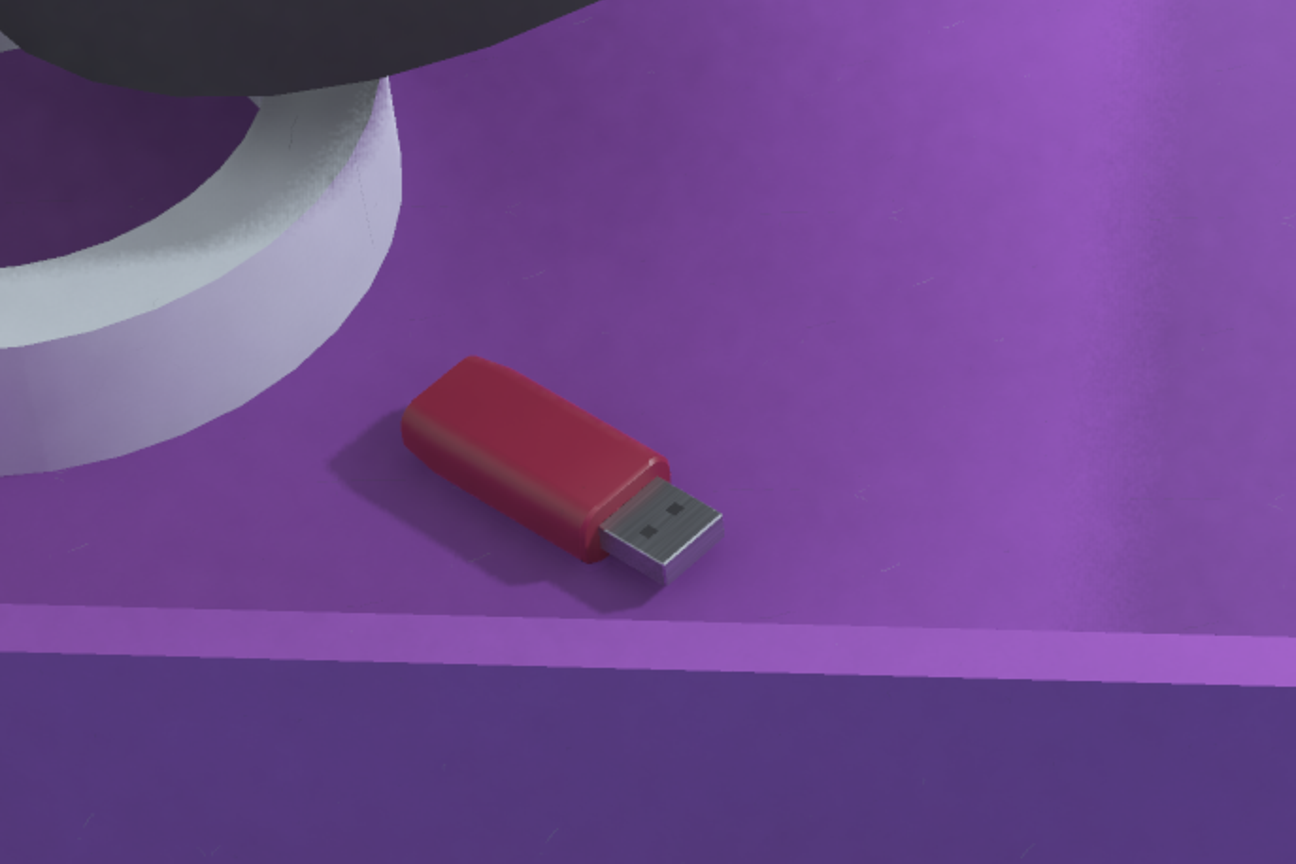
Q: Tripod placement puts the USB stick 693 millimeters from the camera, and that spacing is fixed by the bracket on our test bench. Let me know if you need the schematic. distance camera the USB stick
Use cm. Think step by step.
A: Distance from the camera = 69.3 cm (from the question)
No estimate is needed, so the answer is 69.3 cm.
